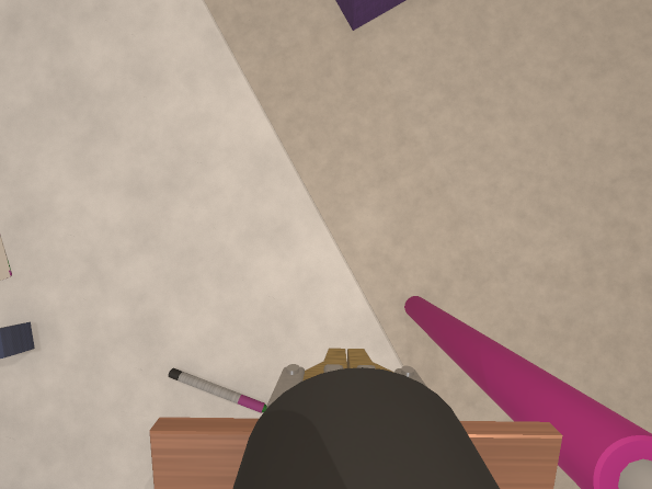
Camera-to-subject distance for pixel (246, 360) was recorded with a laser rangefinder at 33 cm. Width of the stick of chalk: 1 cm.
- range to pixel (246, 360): 33 cm.
